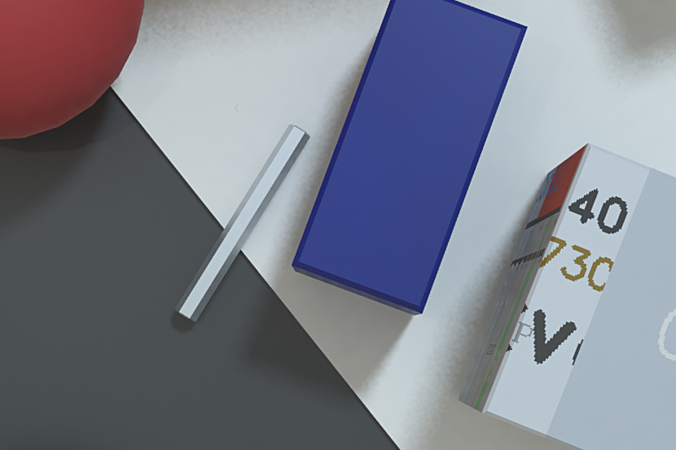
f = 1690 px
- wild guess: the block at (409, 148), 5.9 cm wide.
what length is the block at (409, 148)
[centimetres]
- 7.1 cm
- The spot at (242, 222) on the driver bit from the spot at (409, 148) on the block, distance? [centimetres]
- 5.6 cm
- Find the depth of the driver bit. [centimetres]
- 42.2 cm
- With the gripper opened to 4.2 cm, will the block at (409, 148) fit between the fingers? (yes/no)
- Yes
